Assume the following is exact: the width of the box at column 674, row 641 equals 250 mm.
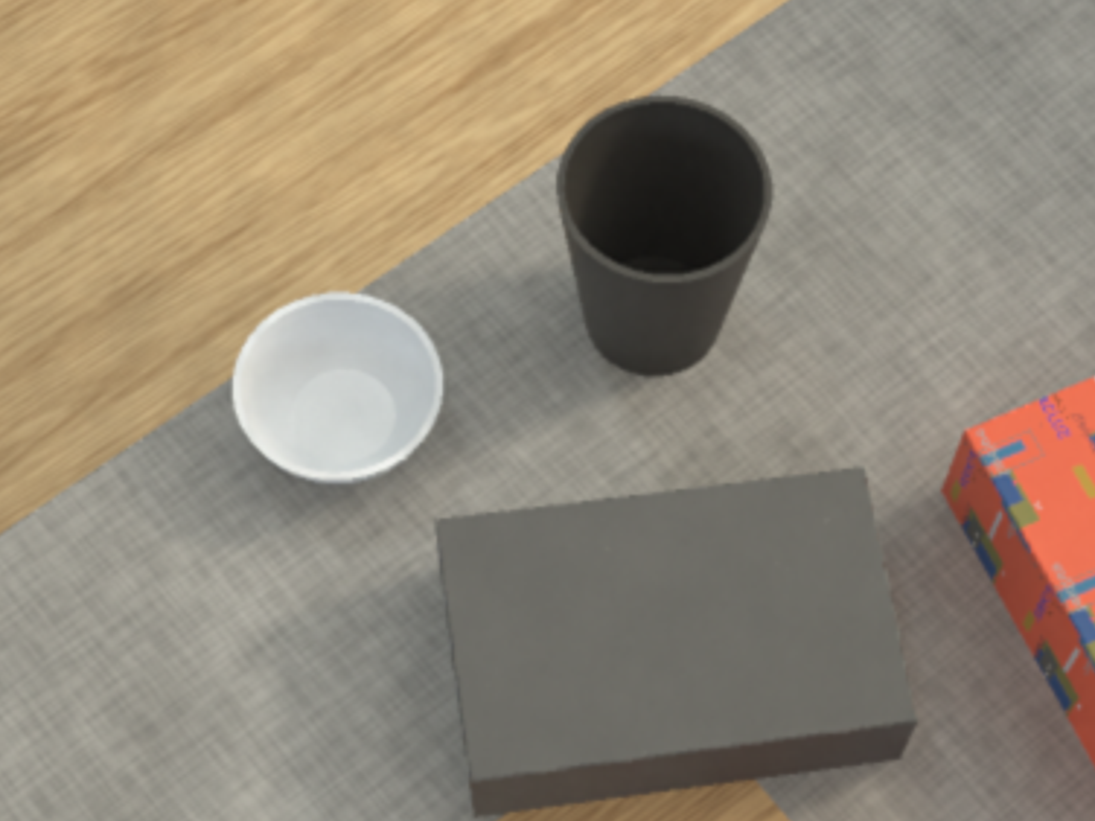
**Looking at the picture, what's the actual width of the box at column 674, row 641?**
250 mm

